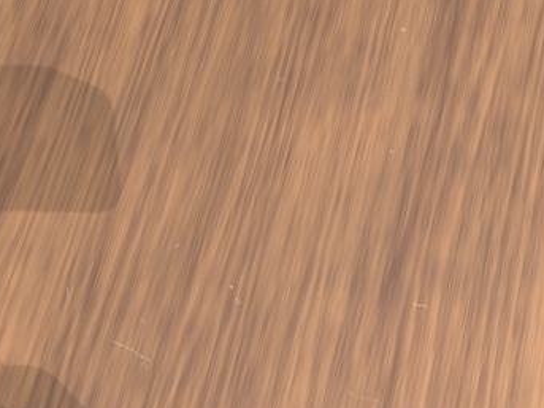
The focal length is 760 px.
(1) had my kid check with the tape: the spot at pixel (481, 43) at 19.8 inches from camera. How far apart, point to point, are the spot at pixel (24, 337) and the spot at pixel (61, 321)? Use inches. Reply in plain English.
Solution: Straight line: 0.9 inches.
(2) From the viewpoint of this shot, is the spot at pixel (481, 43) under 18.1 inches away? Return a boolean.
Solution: false
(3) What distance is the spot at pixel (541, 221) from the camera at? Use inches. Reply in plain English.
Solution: 18.4 inches.
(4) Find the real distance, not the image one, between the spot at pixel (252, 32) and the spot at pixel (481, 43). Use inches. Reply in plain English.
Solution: I get 5.9 inches.
